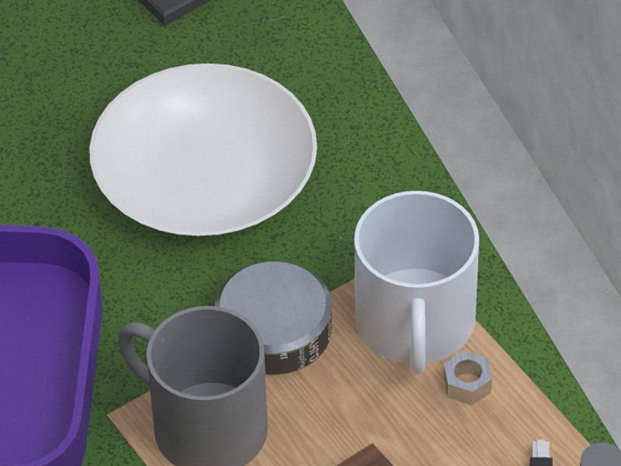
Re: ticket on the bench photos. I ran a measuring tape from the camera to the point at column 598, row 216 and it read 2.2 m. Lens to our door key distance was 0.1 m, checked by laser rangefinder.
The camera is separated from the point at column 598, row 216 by 2.2 m.
